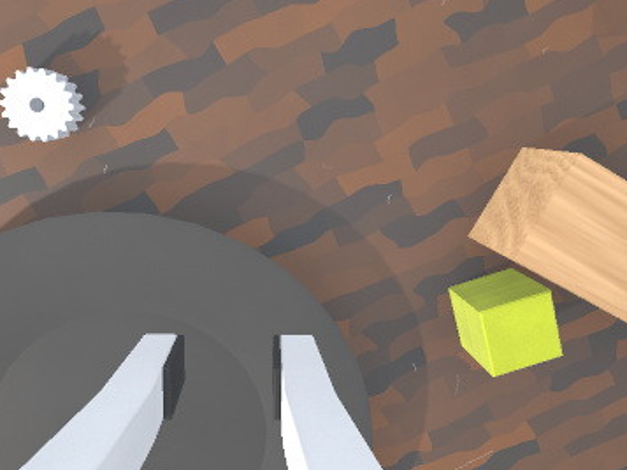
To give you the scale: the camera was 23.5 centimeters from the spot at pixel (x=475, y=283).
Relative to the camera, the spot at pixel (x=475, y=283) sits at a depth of 23.5 centimeters.
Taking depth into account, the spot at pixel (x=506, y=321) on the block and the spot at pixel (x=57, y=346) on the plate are 19.4 centimeters apart.
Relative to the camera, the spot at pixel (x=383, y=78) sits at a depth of 21.1 centimeters.
